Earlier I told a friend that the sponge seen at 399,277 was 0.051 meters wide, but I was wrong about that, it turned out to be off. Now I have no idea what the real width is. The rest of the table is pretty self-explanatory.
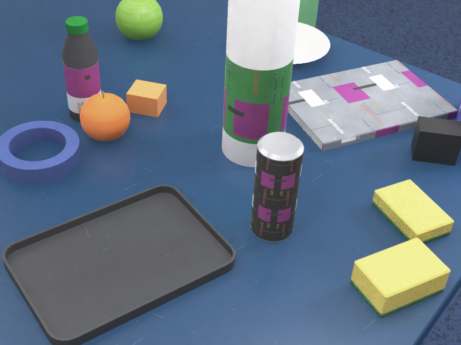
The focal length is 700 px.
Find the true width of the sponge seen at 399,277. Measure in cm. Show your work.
Distance: about 79.2 cm
Edge pixels: (388, 248), (412, 304)
Apparent span = sqrt((412 - 388)^2 + (304 - 248)^2) = 61 px
Real span = distance * apparent span / focal length = 79.2 * 61 / 700 = 6.9 cm
